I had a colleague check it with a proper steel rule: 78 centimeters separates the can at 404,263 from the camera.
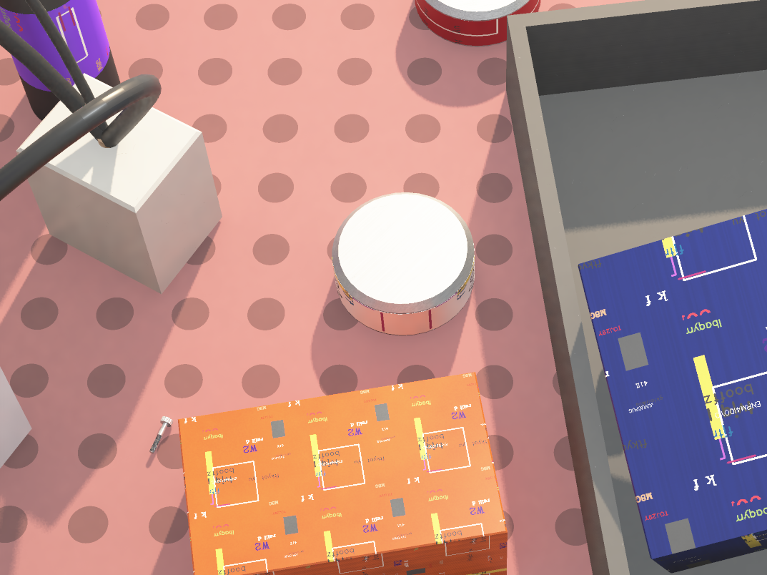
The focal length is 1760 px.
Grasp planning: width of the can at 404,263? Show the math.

Depth = 78.0 cm (given)
Edge pixels: (332, 264), (474, 264)
Size in the image = 474 - 332 = 142 px
Real size = depth * size in the image / focal length = 78.0 * 142 / 1760 = 6.3 cm
